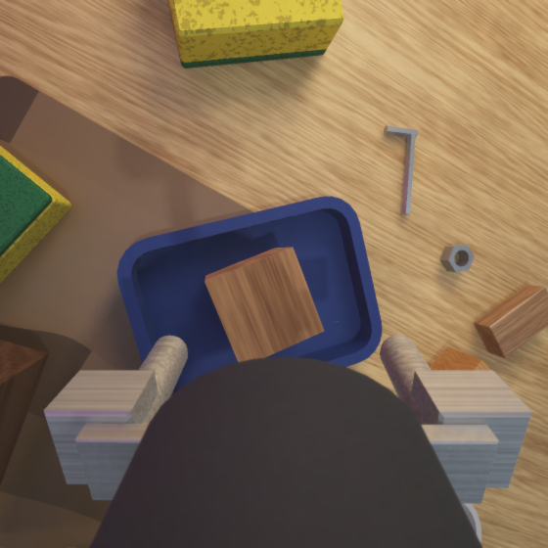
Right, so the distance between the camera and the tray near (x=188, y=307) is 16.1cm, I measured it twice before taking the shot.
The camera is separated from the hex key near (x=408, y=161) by 17.7cm.
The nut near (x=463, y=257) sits 18.7cm from the camera.
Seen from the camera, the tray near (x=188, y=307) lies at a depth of 16.1cm.
